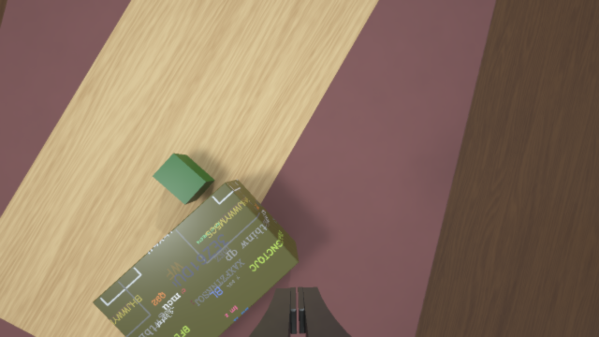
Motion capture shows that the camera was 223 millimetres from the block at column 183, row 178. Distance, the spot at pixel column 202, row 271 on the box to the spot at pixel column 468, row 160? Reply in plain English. Straight line: 961 millimetres.
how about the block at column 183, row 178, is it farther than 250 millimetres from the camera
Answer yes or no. no
